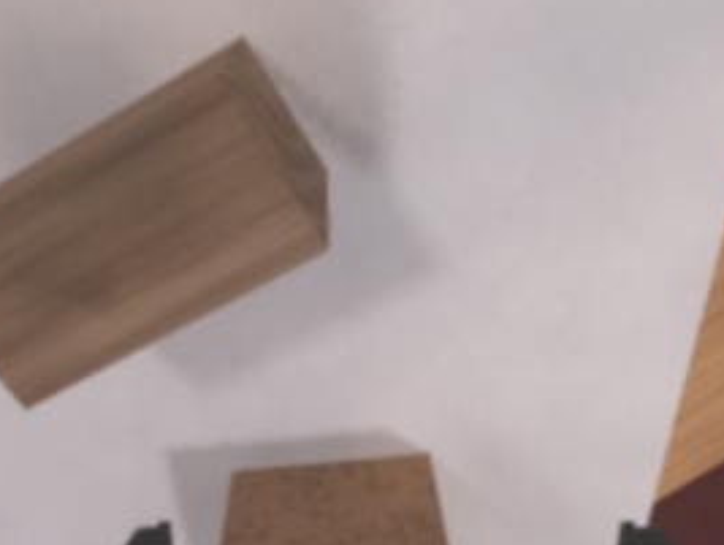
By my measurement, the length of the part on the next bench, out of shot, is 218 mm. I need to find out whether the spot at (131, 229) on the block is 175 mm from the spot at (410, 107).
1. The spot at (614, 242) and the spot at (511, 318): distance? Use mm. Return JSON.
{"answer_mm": 41}
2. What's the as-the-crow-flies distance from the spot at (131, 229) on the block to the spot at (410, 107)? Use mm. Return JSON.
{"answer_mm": 90}
